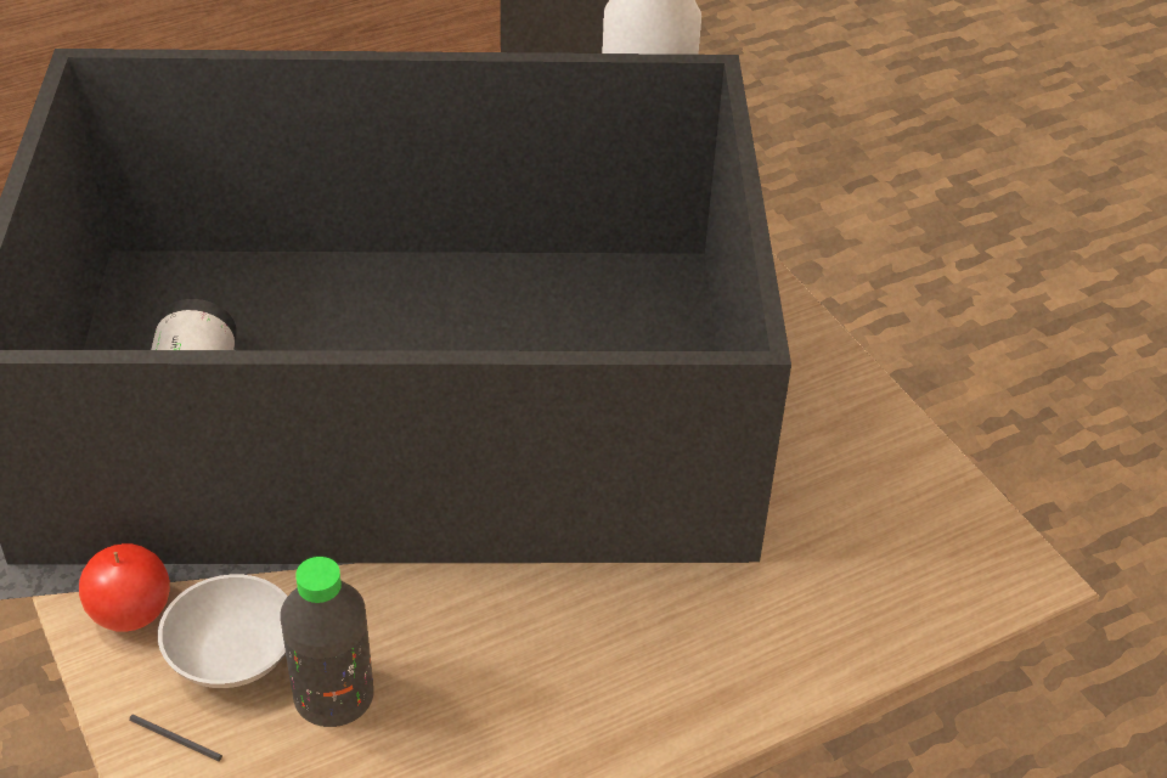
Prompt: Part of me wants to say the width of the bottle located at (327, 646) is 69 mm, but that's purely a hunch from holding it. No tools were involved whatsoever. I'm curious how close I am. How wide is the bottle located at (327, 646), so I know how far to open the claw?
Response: The bottle located at (327, 646): about 57 mm.

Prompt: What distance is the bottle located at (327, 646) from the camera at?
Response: It's roughly 1140 mm from the lens.

